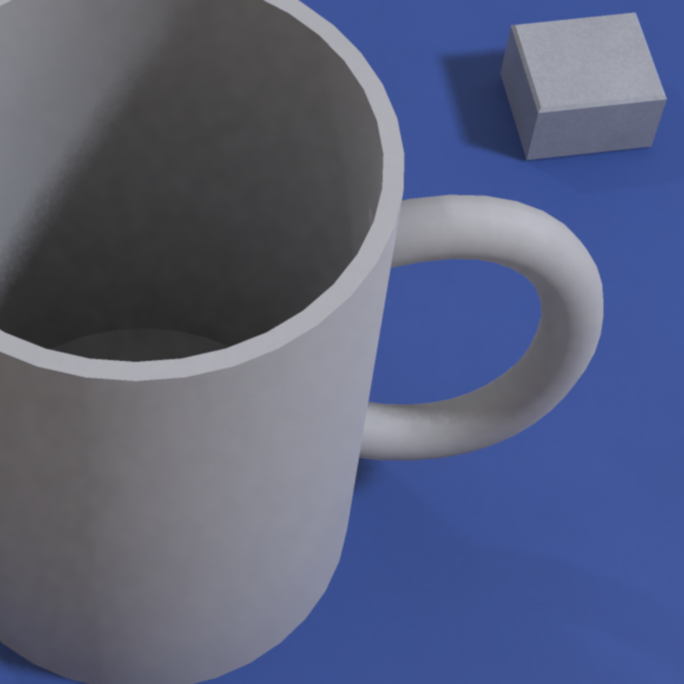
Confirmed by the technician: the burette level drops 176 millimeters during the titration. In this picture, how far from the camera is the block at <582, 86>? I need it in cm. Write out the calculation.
True size: about 3.1 cm
Endpoints: (507, 93), (658, 77)
Size in the image = sqrt((658 - 507)^2 + (93 - 77)^2) = 152 px
Focal length: about 2000 px
Depth = focal length * true size / size in the image = 2000 * 3.1 / 152 = 40.8 cm
